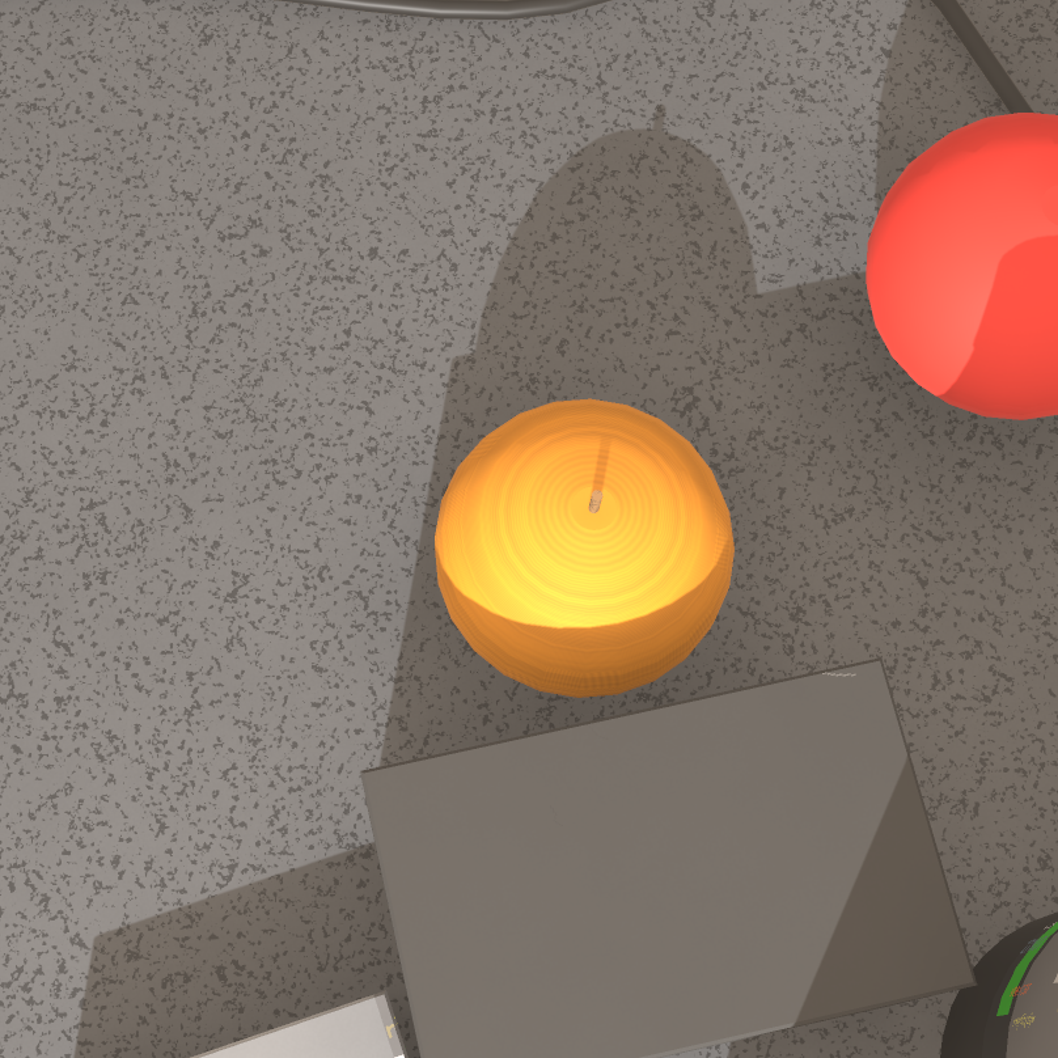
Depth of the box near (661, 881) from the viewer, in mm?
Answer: ~436 mm
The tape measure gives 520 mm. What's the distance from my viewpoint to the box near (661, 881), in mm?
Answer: 520 mm
